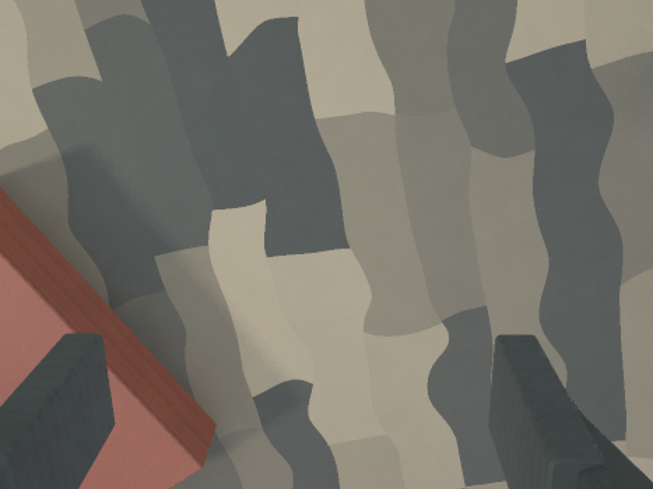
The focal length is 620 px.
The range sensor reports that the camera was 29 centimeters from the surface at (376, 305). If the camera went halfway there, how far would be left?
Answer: 14.5 centimeters
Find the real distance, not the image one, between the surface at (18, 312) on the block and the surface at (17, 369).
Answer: ~2.7 centimeters
